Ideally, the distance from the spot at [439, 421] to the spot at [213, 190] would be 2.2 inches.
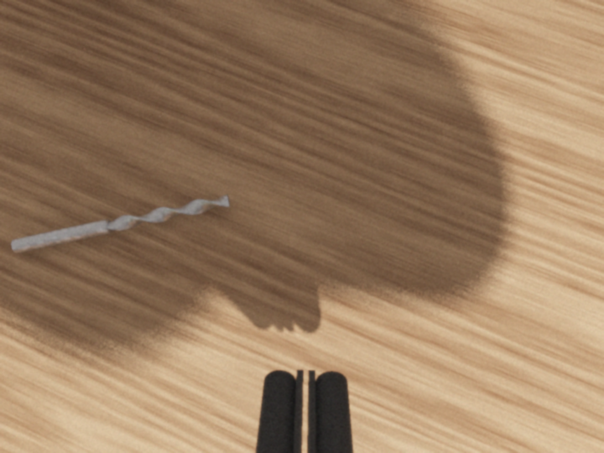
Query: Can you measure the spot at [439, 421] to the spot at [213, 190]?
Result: ~3.2 inches
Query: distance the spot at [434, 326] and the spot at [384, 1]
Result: ~3.5 inches
